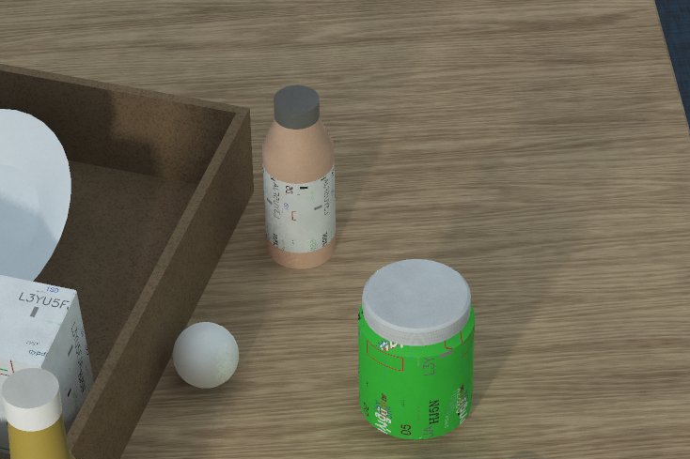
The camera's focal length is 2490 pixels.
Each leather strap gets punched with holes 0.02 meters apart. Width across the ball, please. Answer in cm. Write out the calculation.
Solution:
Depth ≈ 159.6 cm
Endpoints: (173, 355), (238, 355)
Apparent size = 238 − 173 = 65 px
Real size = depth × apparent size ÷ focal length = 159.6 × 65 ÷ 2490 = 4.2 cm
